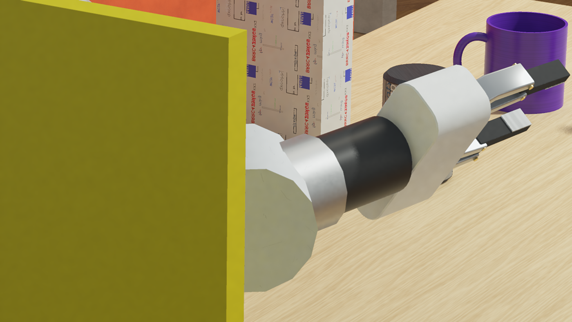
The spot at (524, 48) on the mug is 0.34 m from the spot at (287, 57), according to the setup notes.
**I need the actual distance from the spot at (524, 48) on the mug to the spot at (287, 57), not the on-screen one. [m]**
0.34 m

